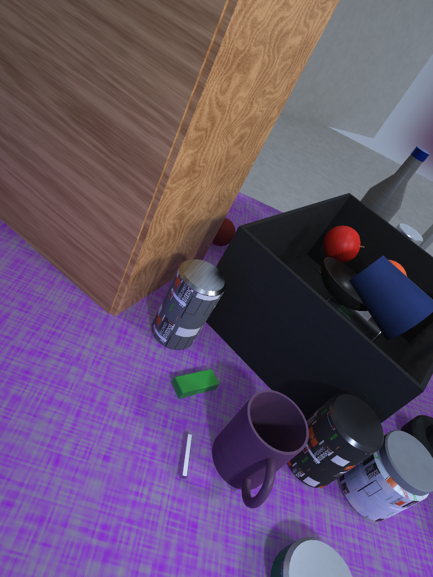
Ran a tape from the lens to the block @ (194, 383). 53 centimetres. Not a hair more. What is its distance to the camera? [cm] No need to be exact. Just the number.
53
